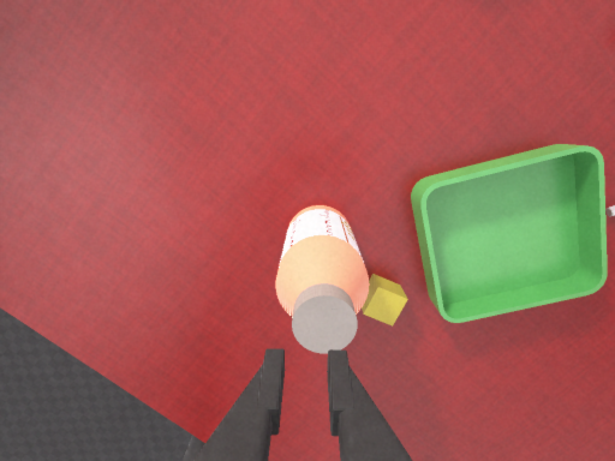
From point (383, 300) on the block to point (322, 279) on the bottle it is 12 cm.
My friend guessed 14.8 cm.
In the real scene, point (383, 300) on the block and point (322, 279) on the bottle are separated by 12 cm, point to point.
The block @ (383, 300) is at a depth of 28.1 cm.
